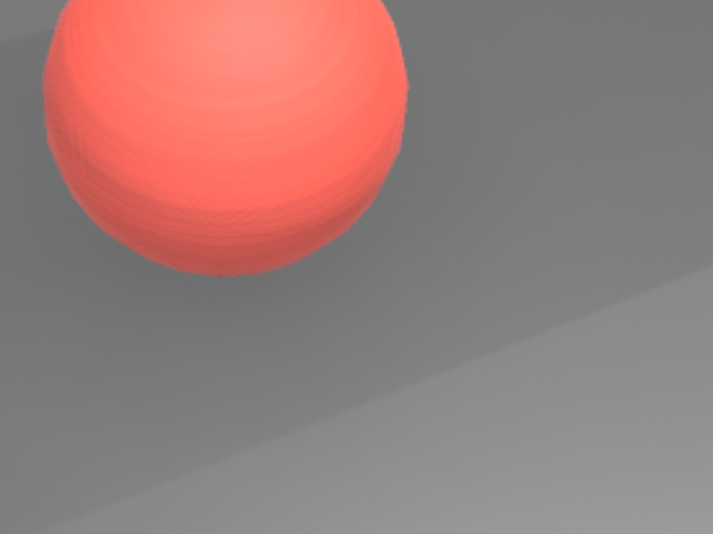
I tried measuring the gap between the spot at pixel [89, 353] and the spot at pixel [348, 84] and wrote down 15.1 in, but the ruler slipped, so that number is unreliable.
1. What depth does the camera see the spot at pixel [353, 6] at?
16.2 in.
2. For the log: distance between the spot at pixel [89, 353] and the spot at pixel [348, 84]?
2.9 in.
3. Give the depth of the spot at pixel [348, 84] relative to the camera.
16 in.
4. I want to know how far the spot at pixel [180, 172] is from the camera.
15.8 in.
